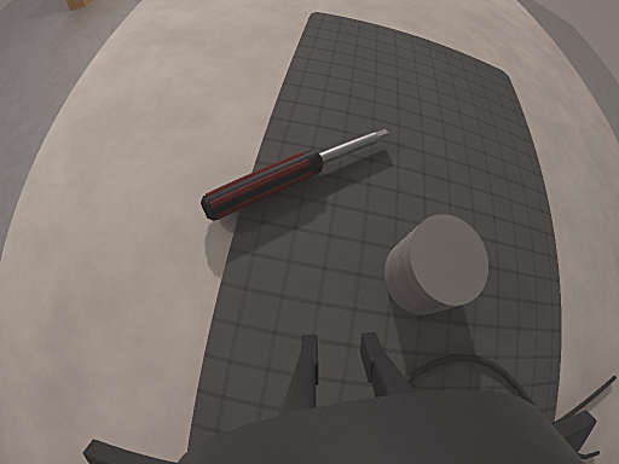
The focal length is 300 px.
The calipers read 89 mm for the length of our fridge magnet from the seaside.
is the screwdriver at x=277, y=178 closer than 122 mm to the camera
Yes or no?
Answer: No.
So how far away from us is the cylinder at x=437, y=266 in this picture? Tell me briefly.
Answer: About 138 mm from the camera.
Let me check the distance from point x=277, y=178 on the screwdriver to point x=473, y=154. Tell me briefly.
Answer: About 166 mm apart.
